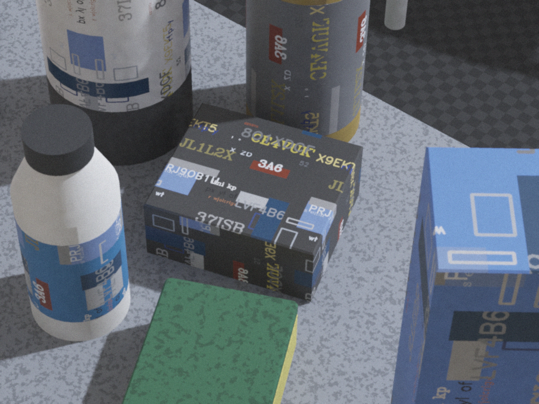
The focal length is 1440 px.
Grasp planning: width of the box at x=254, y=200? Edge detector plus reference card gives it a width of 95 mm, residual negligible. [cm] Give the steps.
Physical size = 9.5 cm (your figure)
There's nothing to calculate: the width is 9.5 cm.
